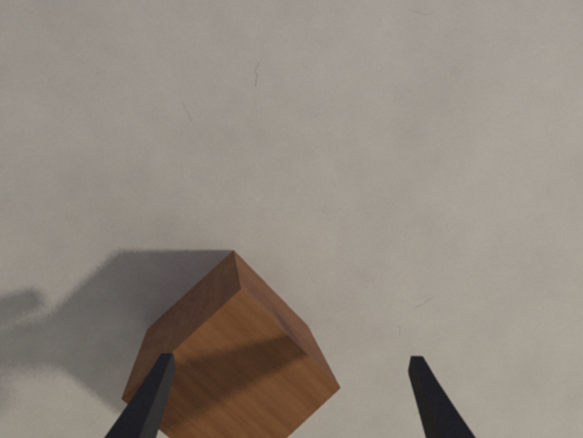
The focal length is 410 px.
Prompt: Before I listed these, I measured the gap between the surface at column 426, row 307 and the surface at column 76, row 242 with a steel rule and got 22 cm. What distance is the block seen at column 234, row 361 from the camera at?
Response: 18 cm.

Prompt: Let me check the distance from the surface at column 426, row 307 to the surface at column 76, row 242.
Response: 22 cm.

